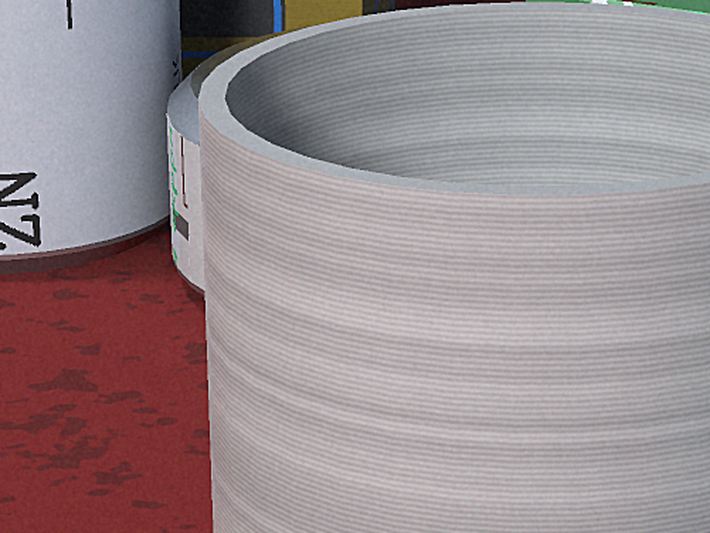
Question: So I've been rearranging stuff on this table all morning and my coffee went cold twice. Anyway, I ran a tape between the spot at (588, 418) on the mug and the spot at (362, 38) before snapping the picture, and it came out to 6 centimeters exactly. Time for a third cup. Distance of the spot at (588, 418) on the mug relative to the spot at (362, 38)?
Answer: 6 centimeters

